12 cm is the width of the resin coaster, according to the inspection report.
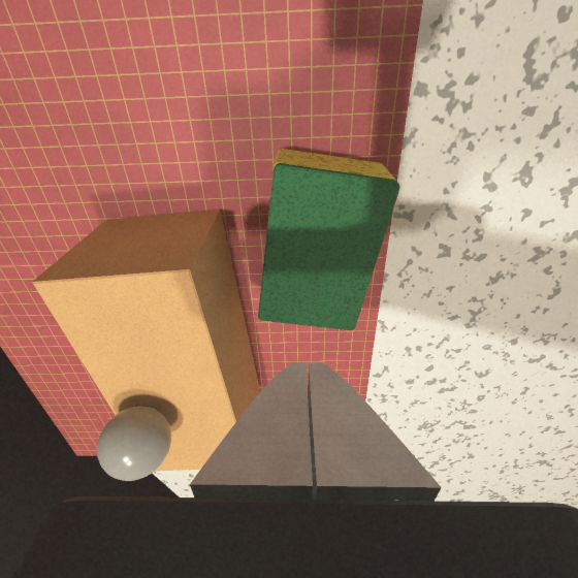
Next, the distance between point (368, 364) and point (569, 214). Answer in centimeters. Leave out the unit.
17.9

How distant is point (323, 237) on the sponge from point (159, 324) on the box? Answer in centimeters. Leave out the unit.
9.8

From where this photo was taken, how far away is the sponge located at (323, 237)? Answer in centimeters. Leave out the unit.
18.6

